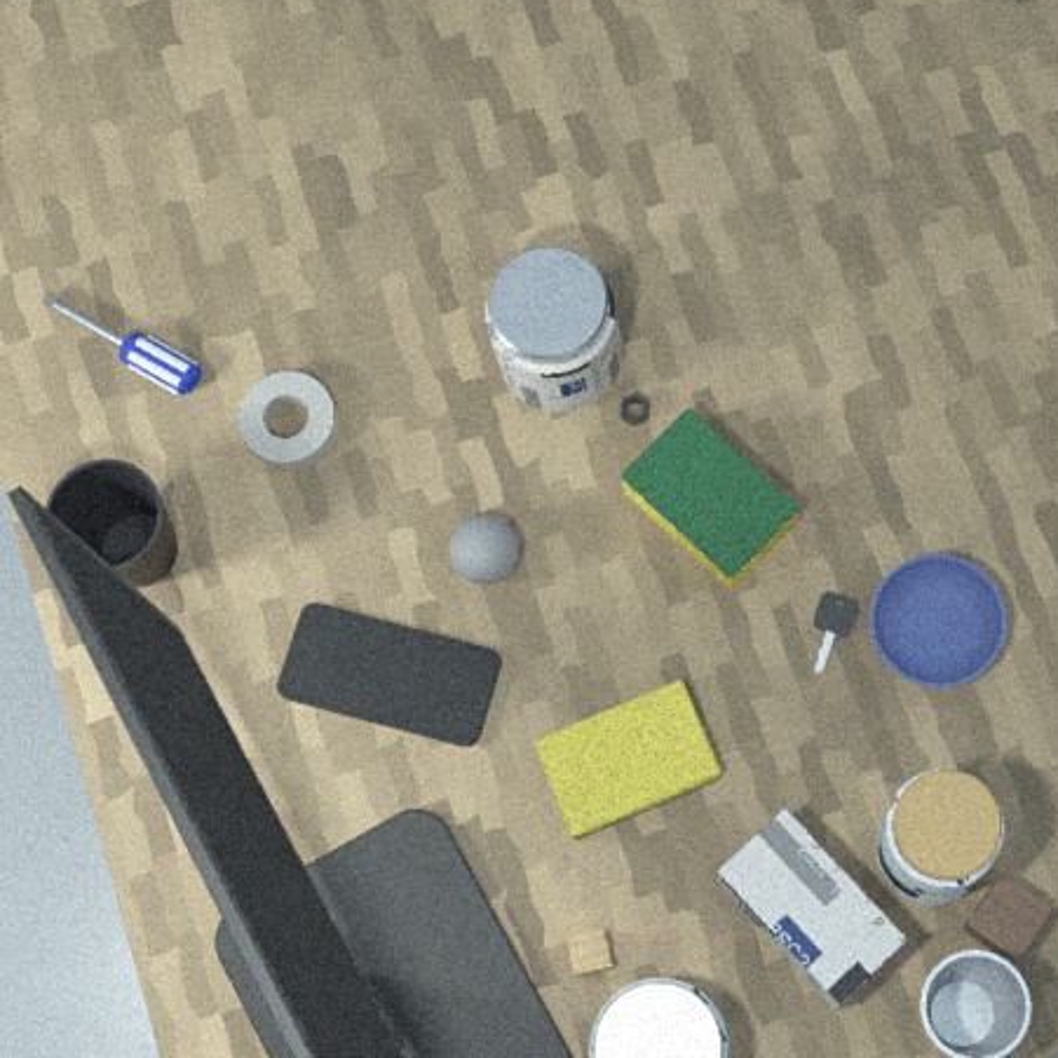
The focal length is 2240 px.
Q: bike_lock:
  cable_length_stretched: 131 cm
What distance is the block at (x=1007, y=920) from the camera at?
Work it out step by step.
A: Actual size ~ 4.0 cm
Edges: (980, 901), (1032, 937)
Apparent size = sqrt((1032 - 980)**2 + (937 - 901)**2) = 63 px
Depth = focal length * actual size / apparent size = 2240 * 4.0 / 63 = 142.2 cm
